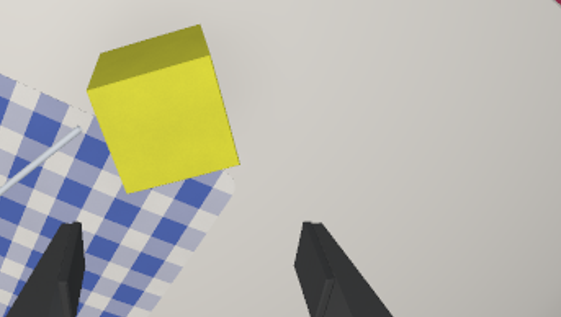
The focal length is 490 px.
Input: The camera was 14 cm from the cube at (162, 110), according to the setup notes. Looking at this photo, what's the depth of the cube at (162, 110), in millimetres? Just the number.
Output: 140
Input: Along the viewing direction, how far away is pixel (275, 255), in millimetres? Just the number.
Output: 228
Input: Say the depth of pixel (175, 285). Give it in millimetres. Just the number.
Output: 225
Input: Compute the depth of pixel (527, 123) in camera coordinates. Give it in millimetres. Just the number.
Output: 227
